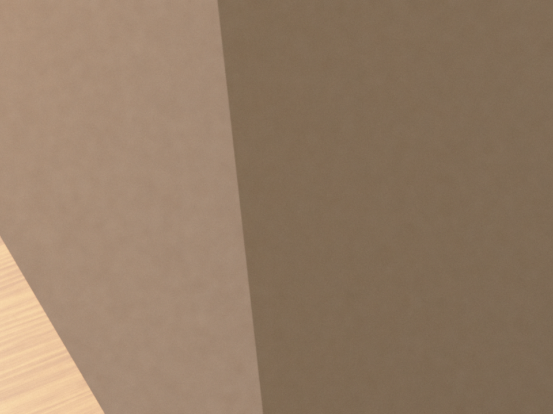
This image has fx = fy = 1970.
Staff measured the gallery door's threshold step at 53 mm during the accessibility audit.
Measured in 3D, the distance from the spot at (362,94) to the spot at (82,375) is 197 mm.
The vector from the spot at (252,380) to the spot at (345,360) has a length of 17 mm.
